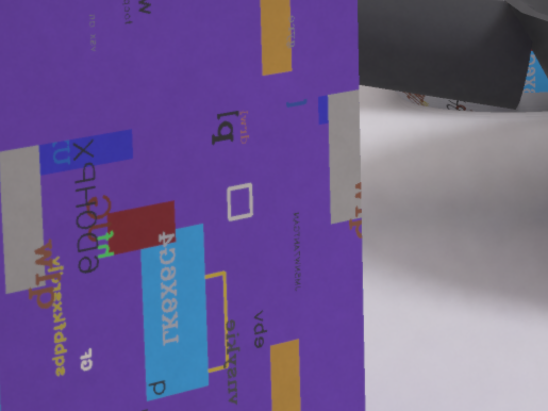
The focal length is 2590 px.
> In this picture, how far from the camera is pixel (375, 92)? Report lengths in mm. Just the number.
710
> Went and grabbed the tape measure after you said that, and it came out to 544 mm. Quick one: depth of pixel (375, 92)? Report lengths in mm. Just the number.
544
